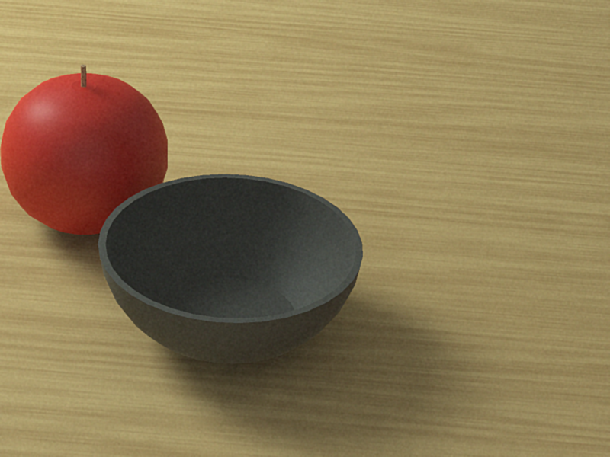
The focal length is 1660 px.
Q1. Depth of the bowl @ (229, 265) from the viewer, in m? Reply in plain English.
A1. Roughly 0.731 m from the viewpoint.

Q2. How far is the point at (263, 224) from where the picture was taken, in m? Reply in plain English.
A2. About 0.732 m from the camera.

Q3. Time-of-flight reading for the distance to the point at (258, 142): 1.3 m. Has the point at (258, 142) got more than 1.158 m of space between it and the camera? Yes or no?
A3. yes

